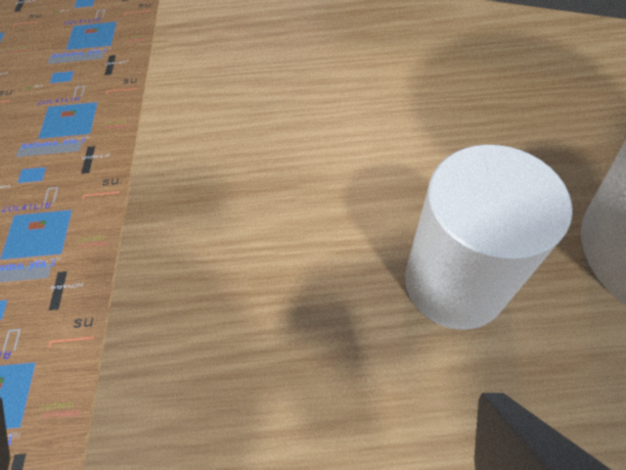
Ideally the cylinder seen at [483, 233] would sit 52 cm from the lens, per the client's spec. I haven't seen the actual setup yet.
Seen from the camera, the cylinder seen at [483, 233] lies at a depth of 12 cm.
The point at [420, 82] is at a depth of 22 cm.
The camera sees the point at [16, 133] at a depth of 113 cm.
